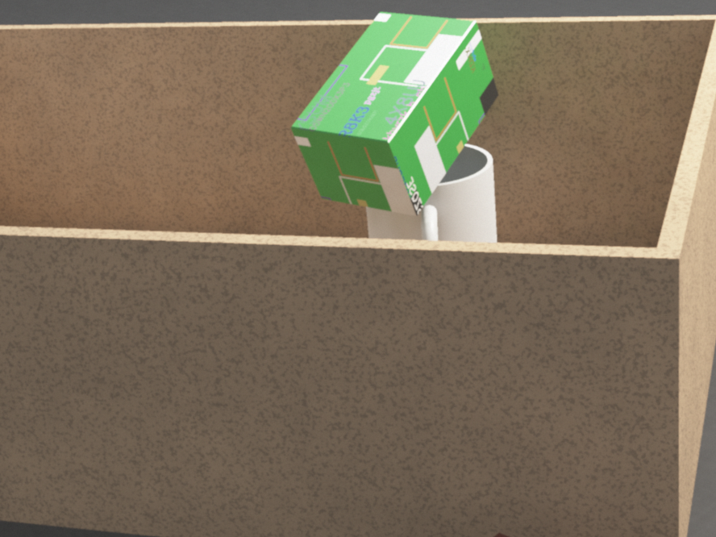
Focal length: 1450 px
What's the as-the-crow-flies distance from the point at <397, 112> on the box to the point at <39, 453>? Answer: approx. 29.6 cm
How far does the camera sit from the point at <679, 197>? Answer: approx. 67.6 cm
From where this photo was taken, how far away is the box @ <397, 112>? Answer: approx. 87.9 cm
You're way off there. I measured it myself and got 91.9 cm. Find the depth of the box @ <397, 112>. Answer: 91.9 cm
